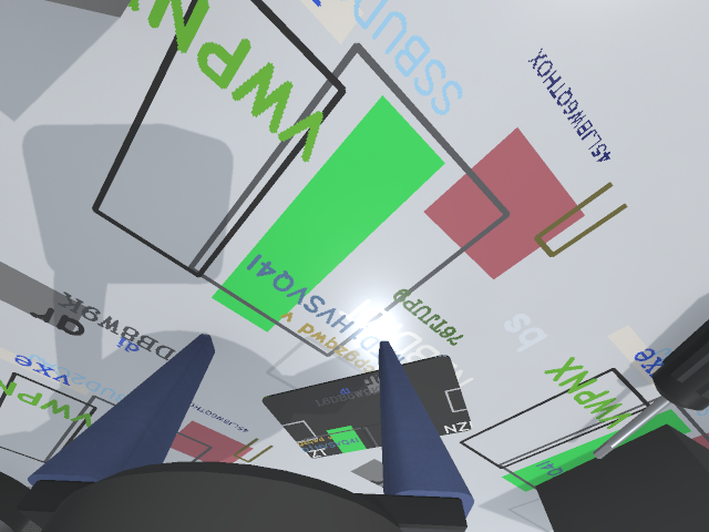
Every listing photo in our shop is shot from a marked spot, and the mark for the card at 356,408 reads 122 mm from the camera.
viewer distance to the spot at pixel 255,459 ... 146 mm.
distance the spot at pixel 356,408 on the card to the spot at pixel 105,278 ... 96 mm.
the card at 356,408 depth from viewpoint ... 122 mm.
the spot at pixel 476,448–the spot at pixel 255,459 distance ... 101 mm.
